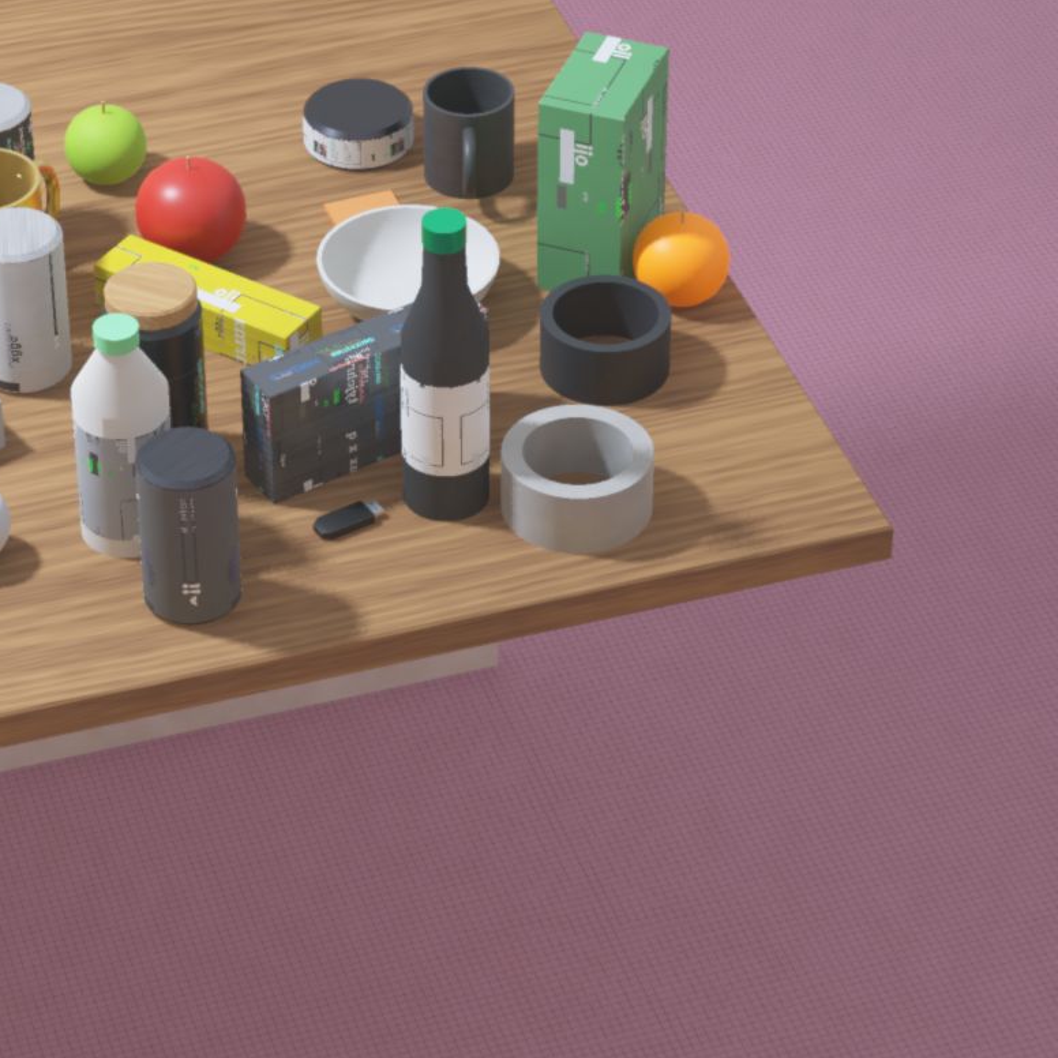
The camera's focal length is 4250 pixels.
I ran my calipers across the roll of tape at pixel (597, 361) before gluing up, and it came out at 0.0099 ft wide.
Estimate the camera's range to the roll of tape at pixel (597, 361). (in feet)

That's 9.8 ft.

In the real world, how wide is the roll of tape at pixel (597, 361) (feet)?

That 0.0099 ft doesn't fit this picture. I'd estimate 0.3 ft.

